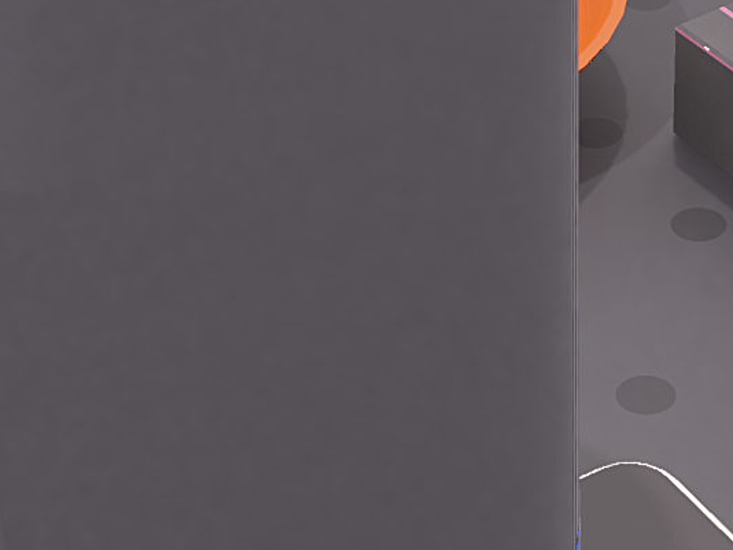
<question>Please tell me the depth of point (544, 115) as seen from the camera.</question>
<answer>0.251 meters.</answer>
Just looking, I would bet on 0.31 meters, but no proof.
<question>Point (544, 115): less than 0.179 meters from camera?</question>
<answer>No.</answer>
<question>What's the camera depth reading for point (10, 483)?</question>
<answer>0.246 meters.</answer>
